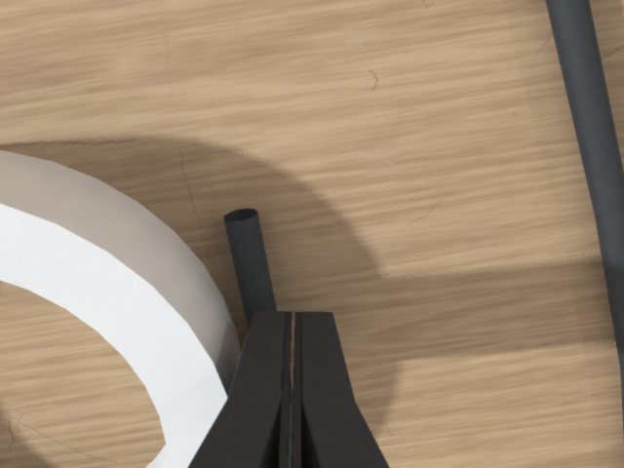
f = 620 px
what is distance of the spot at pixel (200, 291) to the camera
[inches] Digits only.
4.7
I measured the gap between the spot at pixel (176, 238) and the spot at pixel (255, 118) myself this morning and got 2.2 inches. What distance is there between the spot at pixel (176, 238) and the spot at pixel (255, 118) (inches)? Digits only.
2.2
